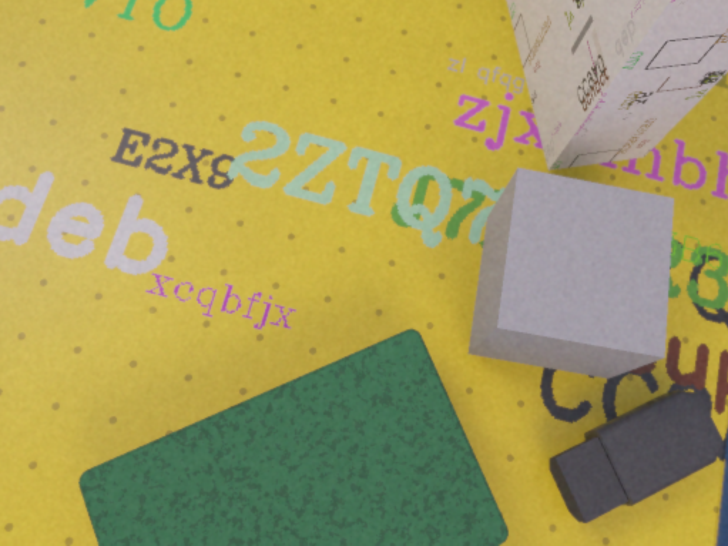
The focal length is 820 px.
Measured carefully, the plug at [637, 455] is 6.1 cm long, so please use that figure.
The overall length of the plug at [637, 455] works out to 6.1 cm.
